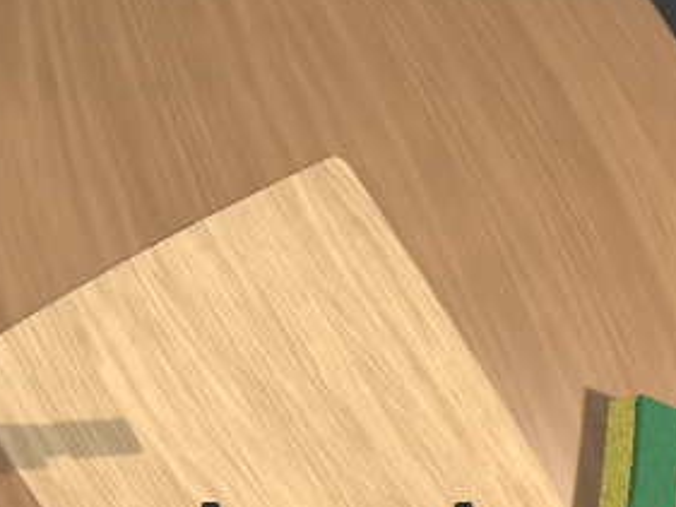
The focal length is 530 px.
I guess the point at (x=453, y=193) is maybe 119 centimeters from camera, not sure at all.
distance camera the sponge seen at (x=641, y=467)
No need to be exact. Approximately 29 centimeters.
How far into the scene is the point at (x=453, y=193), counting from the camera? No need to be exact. Somewhere near 33 centimeters.
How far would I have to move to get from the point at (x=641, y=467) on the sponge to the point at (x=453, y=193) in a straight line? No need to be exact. I get 22 centimeters.
